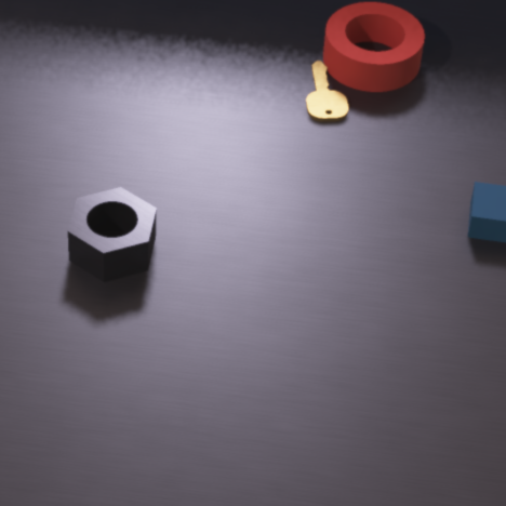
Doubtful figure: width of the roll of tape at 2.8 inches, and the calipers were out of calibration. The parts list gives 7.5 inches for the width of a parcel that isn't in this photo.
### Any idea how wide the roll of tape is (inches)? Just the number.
2

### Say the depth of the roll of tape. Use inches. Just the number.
34.7

